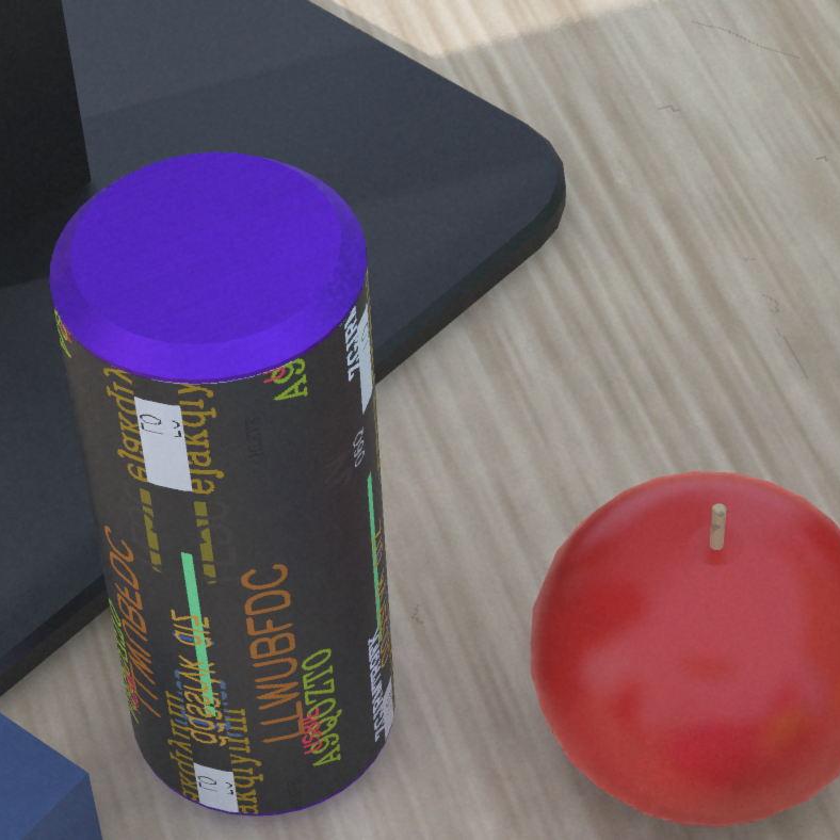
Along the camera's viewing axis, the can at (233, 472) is 0.45 m out.
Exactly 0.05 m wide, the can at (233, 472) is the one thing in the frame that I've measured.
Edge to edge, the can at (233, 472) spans 0.05 m.
